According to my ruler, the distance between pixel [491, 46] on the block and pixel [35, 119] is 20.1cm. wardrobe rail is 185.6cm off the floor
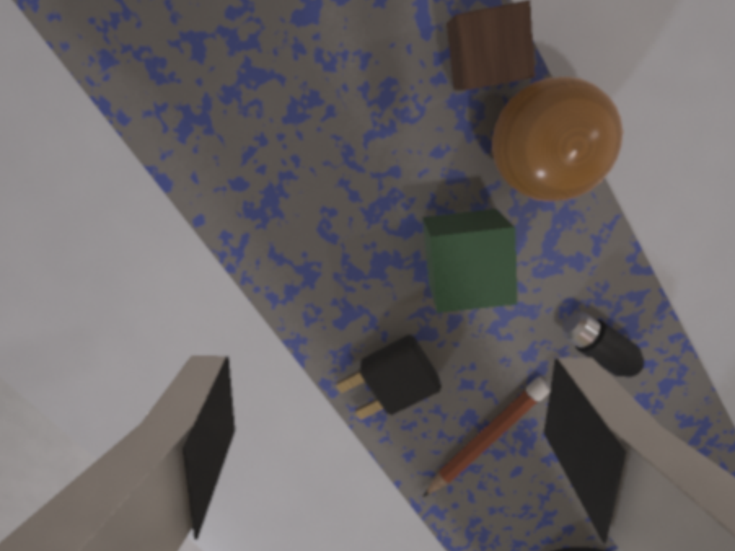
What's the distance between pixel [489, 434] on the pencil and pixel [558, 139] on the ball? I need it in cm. Roughly 15.9cm.
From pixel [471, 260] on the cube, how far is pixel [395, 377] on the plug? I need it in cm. Roughly 7.5cm.
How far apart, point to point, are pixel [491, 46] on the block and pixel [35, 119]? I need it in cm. 20.1cm.
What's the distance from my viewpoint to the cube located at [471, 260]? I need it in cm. Roughly 21cm.
